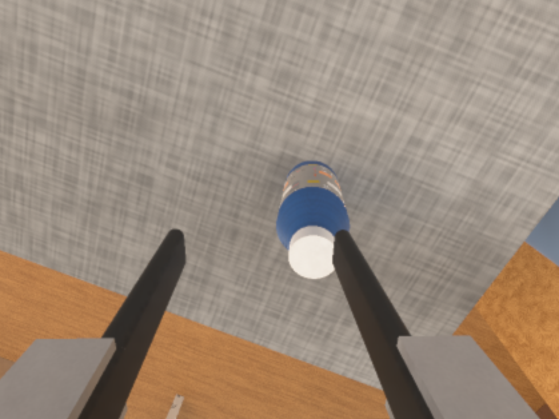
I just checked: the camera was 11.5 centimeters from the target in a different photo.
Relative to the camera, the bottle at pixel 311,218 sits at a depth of 20.4 centimeters.
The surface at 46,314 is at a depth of 168.9 centimeters.
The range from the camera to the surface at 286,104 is 28.9 centimeters.
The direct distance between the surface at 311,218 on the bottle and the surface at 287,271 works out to 16.9 centimeters.
